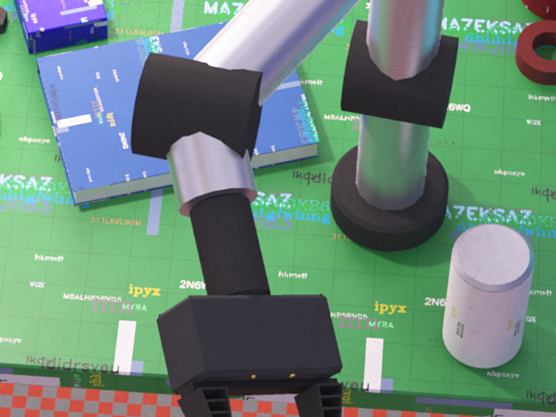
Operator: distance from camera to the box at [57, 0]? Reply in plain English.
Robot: Somewhere near 8.9 ft.
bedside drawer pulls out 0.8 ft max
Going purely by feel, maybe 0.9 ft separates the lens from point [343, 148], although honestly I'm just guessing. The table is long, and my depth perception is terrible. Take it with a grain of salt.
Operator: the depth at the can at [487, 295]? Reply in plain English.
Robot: It's about 8 ft away.
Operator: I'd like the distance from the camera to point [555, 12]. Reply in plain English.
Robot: The camera is 8.9 ft from point [555, 12].
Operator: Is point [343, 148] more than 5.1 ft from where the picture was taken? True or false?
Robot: True
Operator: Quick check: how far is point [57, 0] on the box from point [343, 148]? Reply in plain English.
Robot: Around 0.9 ft, point to point.
